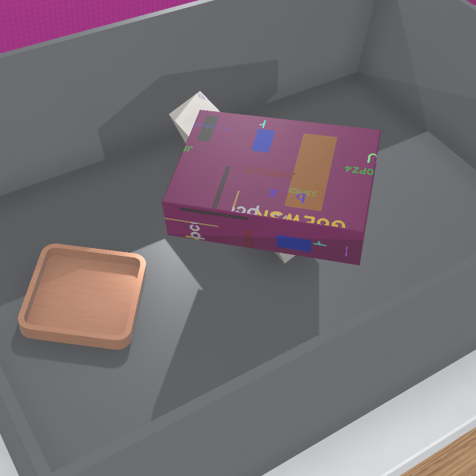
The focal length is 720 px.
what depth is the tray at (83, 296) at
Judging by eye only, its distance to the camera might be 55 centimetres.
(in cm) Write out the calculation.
Physical span ≈ 10.5 cm
Endpoints: (28, 288), (139, 303)
Apparent span = sqrt((139 - 28)^2 + (303 - 288)^2) = 112 px
Distance from the camera = focal length * physical span / apparent span = 720 * 10.5 / 112 = 67.5 cm
